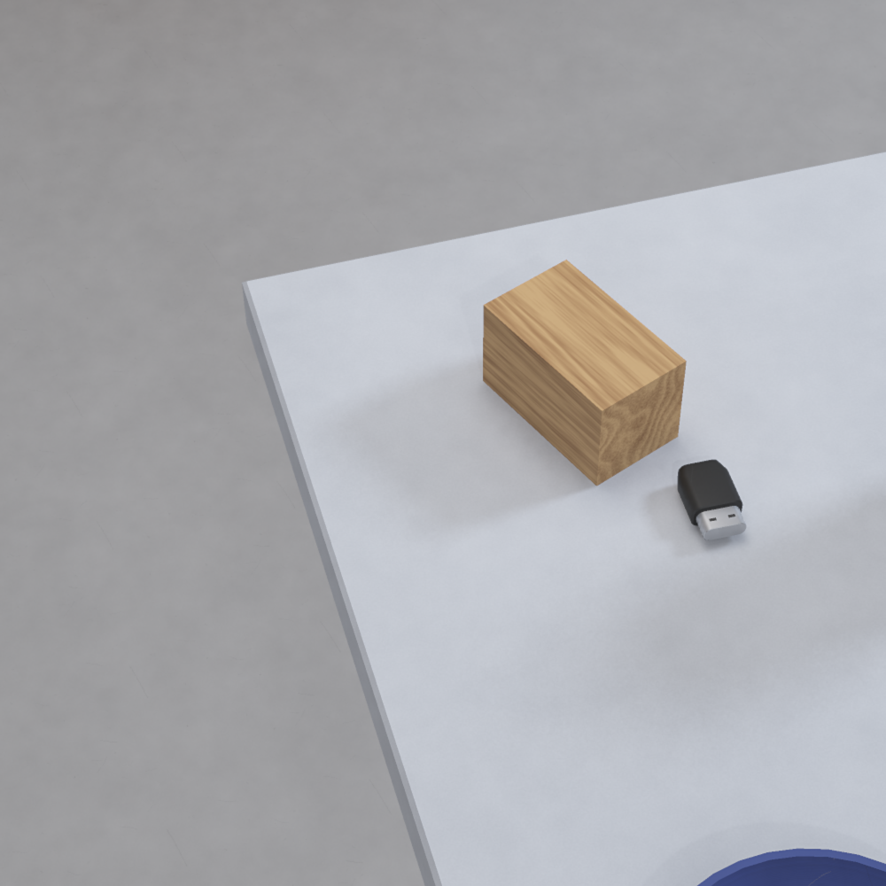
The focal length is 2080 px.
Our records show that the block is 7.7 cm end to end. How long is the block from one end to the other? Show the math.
Real size = 7.7 cm (given)
So the length is 7.7 cm.
